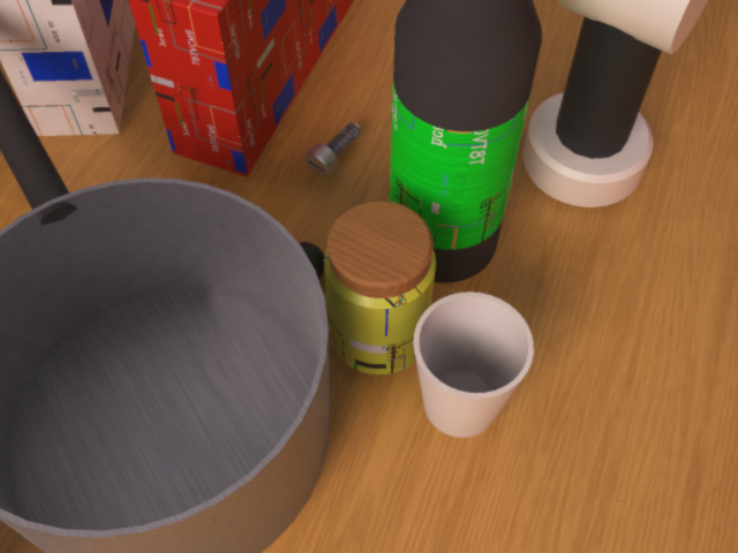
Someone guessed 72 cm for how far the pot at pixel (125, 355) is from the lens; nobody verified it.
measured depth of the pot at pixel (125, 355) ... 55 cm
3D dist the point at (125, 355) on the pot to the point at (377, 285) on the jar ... 18.9 cm
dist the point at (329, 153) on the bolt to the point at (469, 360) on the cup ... 18.6 cm
